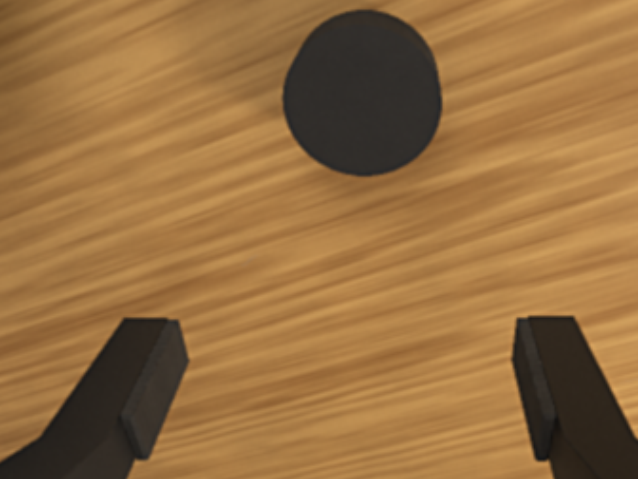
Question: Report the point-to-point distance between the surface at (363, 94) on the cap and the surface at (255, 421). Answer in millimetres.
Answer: 218 millimetres

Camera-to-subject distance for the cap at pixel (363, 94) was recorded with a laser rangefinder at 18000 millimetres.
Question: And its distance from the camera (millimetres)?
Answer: I think there's been a mix-up: it looks like 201 millimetres, not 18000 millimetres.

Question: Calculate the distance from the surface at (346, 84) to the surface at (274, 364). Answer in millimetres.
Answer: 172 millimetres

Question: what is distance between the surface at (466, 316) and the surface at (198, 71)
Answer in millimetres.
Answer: 169 millimetres

